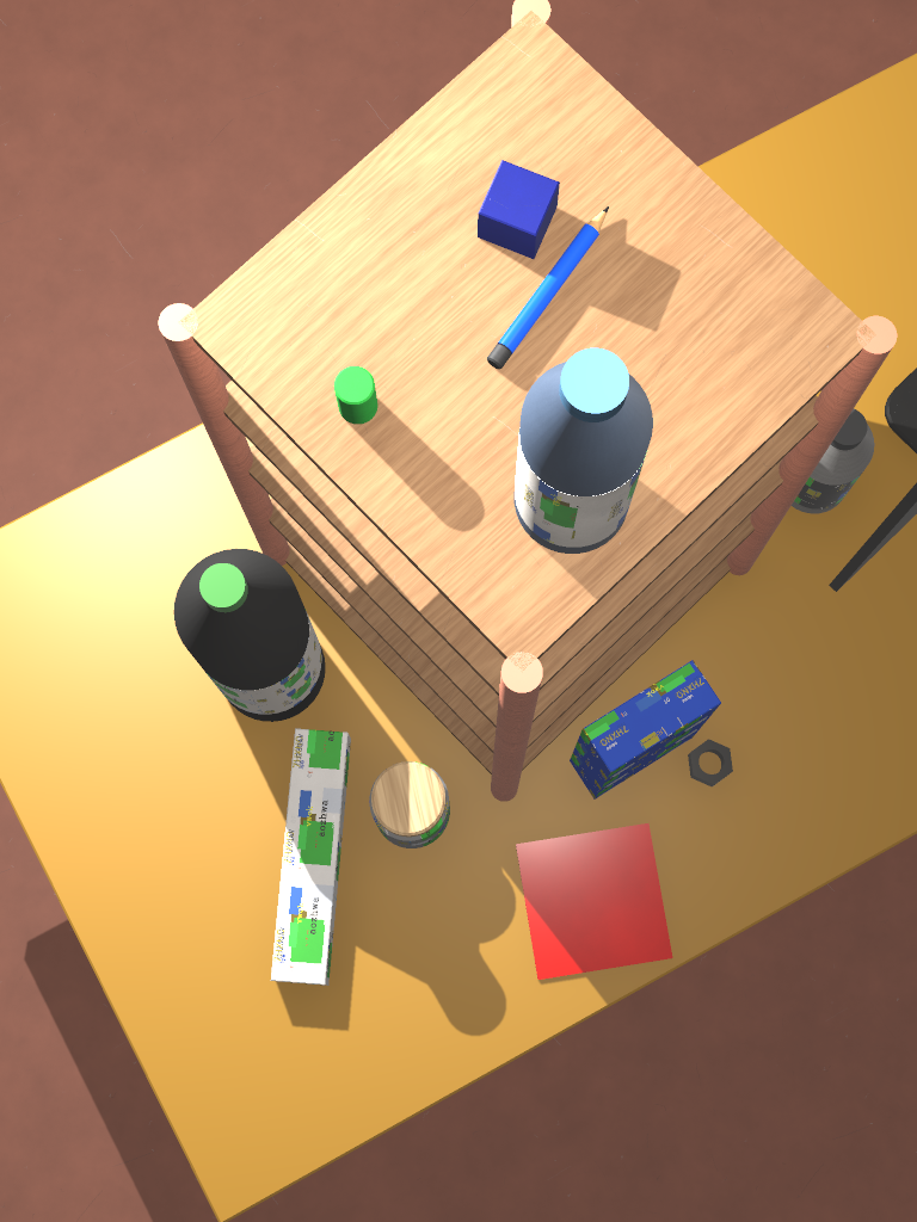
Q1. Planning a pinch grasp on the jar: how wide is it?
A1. 59 mm, roughly.

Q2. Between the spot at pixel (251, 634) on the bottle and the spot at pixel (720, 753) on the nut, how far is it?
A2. Somewhere around 430 mm.

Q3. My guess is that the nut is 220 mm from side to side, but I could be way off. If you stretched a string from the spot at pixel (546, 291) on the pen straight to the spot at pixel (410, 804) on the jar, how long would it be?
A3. 513 mm

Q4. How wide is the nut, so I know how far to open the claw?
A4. I'd say 39 mm.

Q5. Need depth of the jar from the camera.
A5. The jar sits about 1407 mm away.

